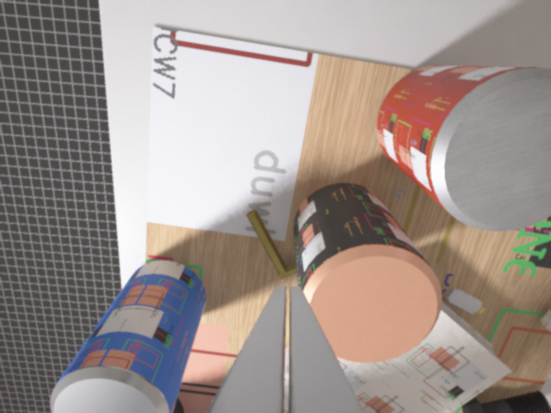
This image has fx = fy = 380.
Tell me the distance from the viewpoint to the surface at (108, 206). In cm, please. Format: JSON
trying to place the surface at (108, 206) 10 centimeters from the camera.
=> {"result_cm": 122.3}
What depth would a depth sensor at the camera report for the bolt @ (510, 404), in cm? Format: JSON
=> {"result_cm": 33.9}
